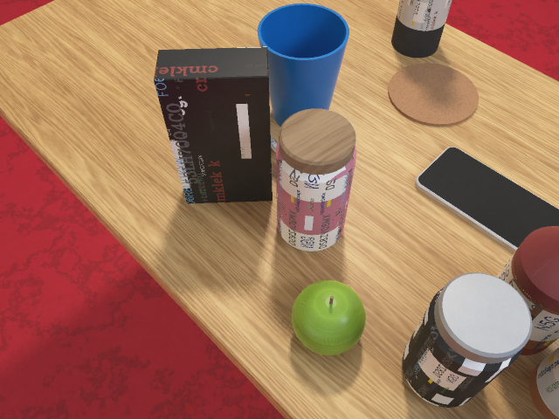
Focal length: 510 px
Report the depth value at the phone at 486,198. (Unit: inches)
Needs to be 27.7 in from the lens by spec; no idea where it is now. 19.9 in
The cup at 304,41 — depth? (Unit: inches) 21.6 in
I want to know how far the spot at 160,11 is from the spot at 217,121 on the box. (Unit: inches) 14.3 in
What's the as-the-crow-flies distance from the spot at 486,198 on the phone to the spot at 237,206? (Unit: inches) 9.8 in
